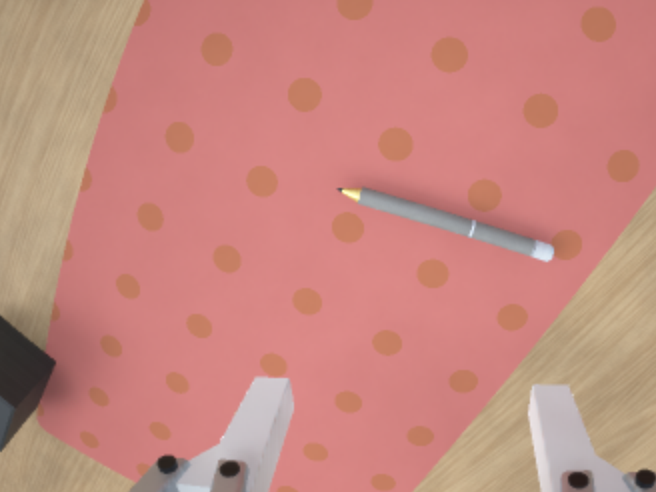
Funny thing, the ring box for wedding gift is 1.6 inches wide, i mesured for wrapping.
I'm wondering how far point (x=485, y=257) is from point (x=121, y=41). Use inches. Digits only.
7
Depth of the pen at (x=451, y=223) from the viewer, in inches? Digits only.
8.8
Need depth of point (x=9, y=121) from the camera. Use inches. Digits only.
10
